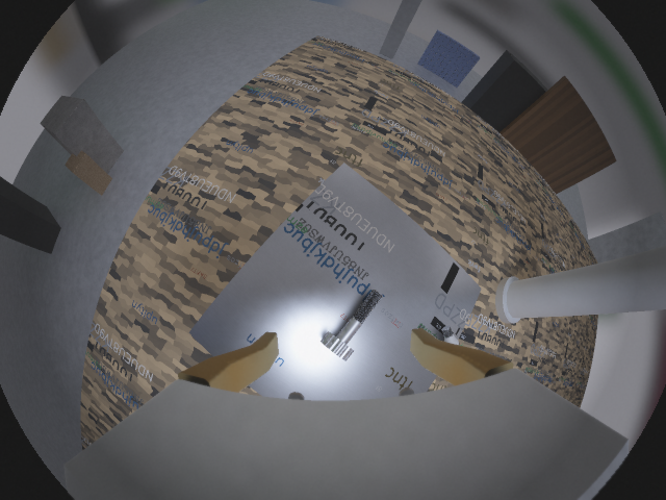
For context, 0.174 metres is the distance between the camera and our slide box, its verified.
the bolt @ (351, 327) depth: 0.242 metres
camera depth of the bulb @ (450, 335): 0.274 metres
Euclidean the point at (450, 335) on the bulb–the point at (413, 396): 0.279 metres
